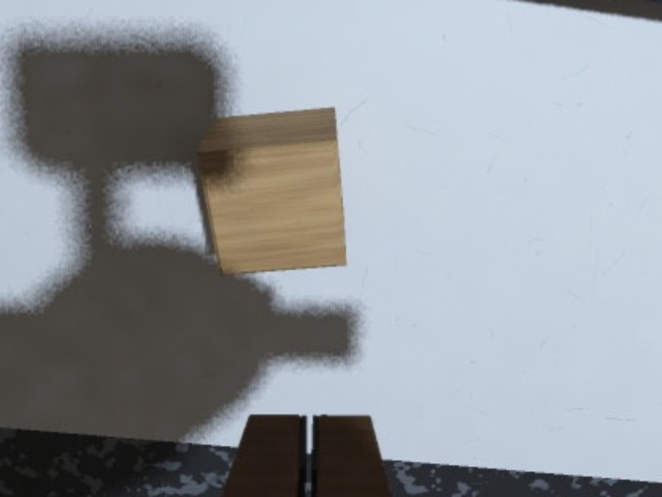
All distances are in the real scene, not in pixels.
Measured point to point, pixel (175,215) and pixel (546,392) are 17 cm apart.
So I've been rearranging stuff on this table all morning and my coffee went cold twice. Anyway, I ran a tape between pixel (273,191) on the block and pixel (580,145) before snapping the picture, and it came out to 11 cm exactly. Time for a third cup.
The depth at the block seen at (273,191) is 19 cm.
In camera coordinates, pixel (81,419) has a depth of 28 cm.
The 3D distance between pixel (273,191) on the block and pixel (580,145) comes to 11 cm.
